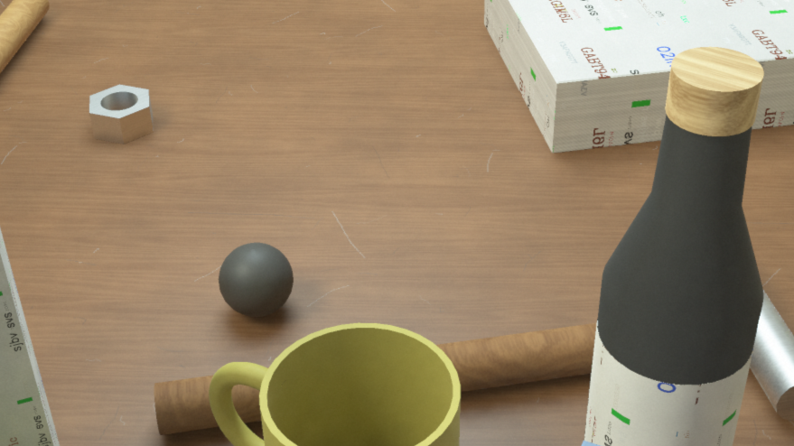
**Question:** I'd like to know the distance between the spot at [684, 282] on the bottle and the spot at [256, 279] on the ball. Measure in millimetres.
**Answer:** About 267 mm.

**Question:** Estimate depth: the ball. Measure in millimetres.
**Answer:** It's roughly 610 mm from the lens.

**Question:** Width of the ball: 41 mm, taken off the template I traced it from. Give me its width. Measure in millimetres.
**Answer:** 41 mm wide.

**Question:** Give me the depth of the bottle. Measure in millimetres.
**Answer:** It's 438 mm away.

